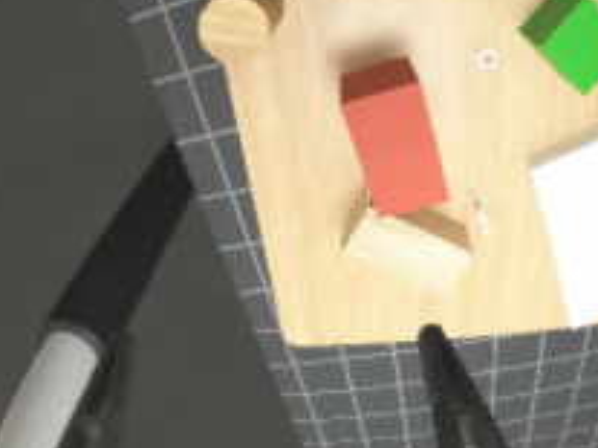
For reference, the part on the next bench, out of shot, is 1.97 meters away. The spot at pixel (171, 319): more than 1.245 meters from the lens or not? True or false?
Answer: true
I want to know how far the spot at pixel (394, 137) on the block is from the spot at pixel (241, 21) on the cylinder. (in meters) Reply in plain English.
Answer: ~0.114 meters
